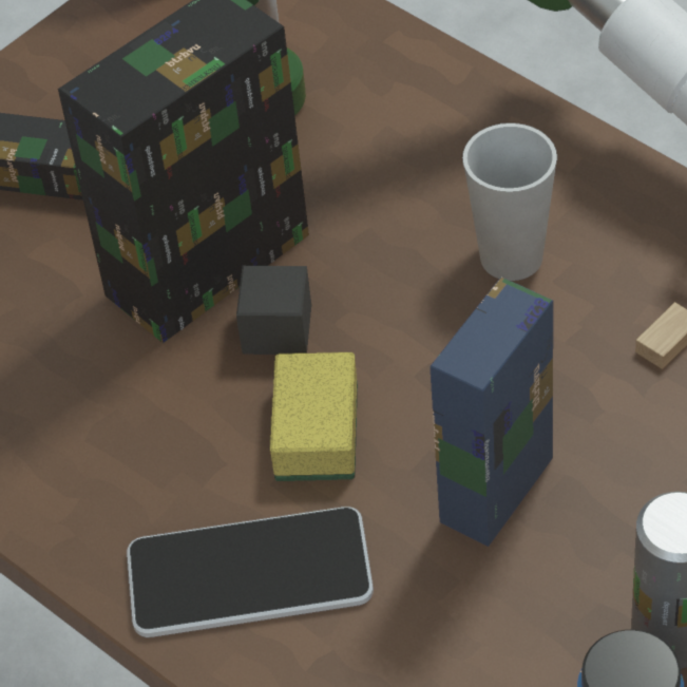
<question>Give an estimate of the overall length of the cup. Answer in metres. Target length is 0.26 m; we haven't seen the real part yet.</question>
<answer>0.12 m</answer>
